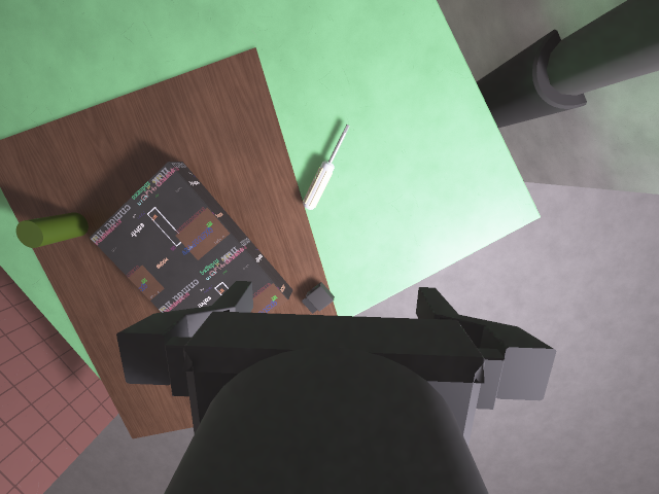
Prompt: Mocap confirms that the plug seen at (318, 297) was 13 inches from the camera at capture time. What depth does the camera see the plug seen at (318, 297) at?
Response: That's 13 inches.

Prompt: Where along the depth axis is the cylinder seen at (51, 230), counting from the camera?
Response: 11.8 inches from the camera.

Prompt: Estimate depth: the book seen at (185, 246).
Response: 12.2 inches.

